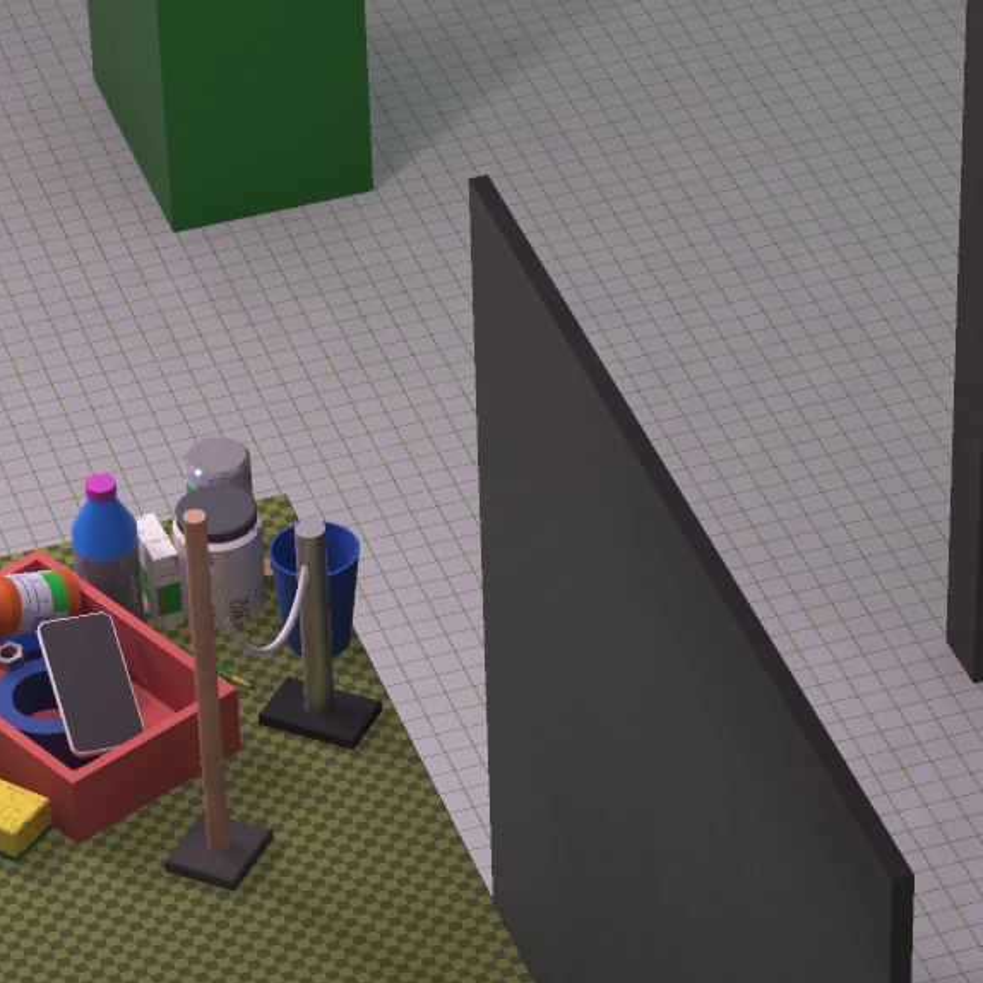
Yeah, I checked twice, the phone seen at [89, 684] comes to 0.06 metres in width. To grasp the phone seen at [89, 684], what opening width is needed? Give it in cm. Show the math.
Real span = 6.0 cm, as given
Answer: 6.0 cm
